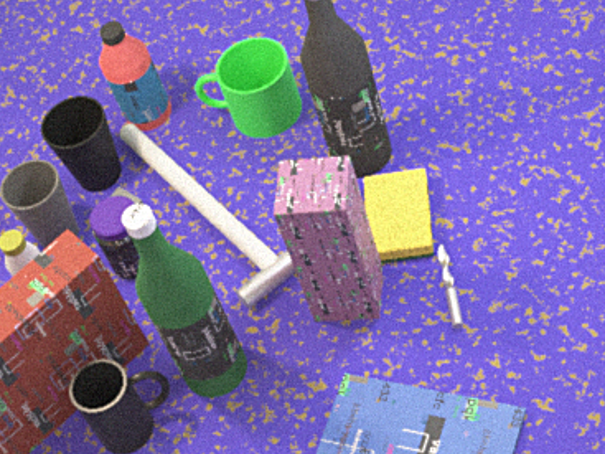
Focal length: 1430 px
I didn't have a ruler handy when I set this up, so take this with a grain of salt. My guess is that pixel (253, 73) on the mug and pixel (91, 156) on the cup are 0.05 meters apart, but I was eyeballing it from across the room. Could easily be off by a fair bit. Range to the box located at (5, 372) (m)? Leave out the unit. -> 1.52
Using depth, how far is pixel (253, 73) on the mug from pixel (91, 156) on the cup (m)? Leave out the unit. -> 0.24
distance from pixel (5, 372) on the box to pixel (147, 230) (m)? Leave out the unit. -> 0.26
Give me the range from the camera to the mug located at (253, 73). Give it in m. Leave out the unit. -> 1.86
